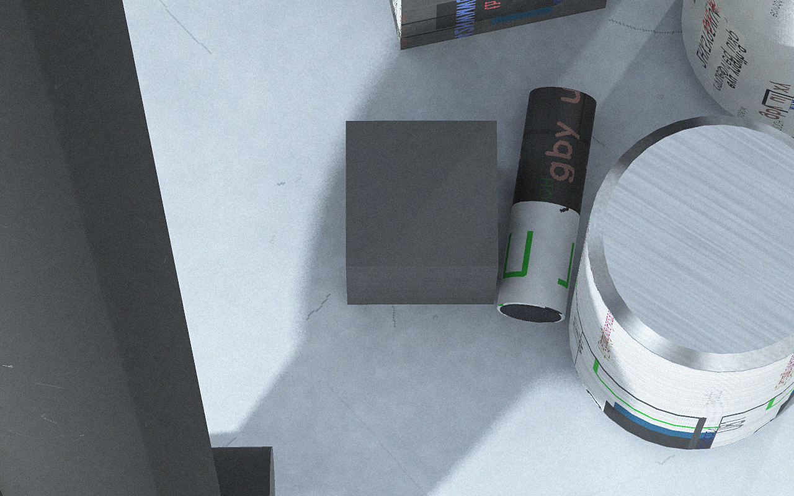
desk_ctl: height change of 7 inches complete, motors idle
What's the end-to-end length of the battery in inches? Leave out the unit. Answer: 2.8
